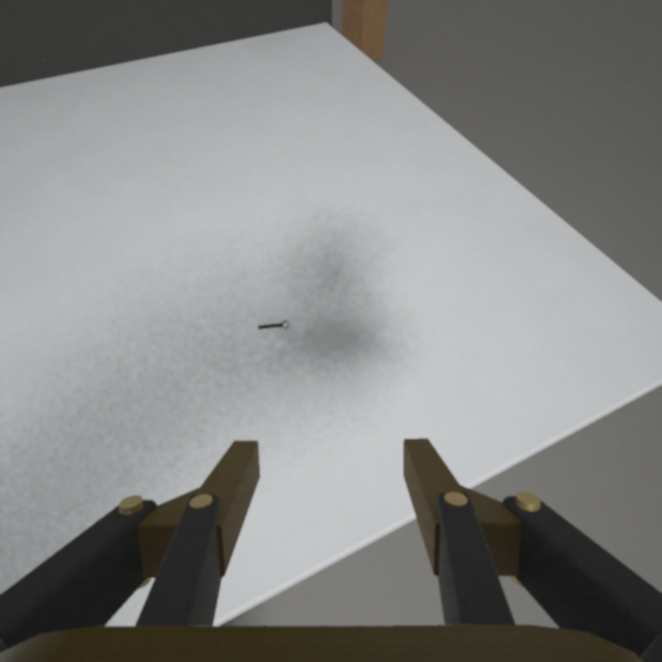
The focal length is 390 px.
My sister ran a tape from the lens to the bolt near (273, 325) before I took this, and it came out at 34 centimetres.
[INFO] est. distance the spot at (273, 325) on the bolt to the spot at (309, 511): 15.2 centimetres
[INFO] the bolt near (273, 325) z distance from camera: 34 centimetres
